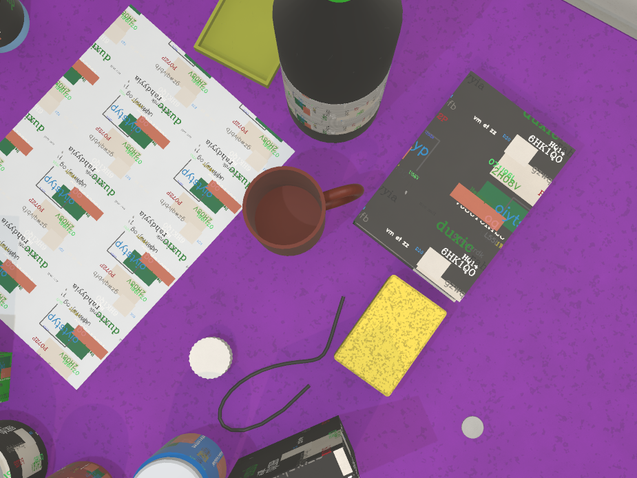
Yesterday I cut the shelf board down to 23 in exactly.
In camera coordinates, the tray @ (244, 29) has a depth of 32 in.
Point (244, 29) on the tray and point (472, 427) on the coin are 17 in apart.
